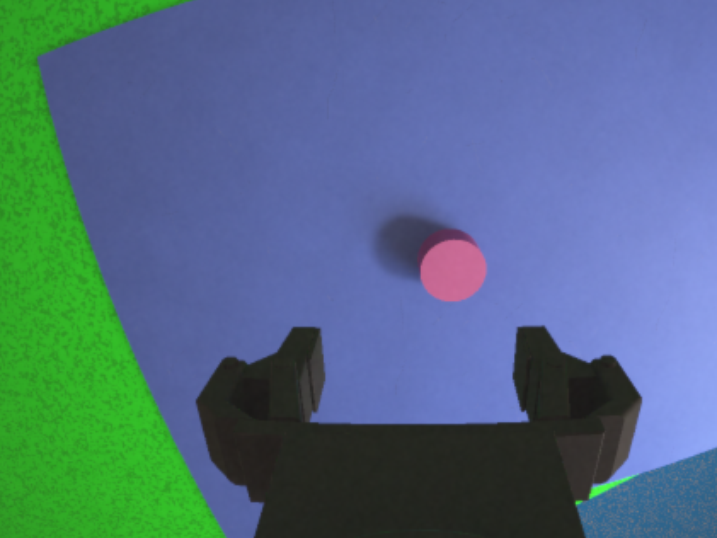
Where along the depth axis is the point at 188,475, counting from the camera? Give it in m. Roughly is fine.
~0.45m.
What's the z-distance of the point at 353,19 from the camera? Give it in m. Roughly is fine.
~0.32m.
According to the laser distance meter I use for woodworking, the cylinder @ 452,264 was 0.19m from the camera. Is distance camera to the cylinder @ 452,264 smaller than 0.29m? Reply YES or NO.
YES.
